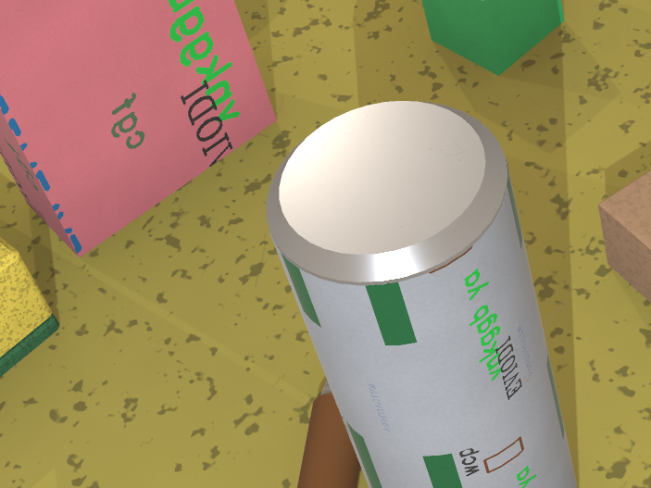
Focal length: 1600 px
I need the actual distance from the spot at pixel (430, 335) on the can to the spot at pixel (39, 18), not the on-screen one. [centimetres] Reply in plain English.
Straight-line distance, the spot at pixel (430, 335) on the can to the spot at pixel (39, 18): 19.7 cm.
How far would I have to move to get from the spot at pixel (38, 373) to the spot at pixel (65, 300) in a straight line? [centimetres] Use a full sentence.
Measured in 3D, the distance from the spot at pixel (38, 373) to the spot at pixel (65, 300) is 3 cm.
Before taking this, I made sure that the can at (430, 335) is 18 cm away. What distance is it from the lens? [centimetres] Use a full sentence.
The z-distance from the camera to the can at (430, 335) is 18 cm.
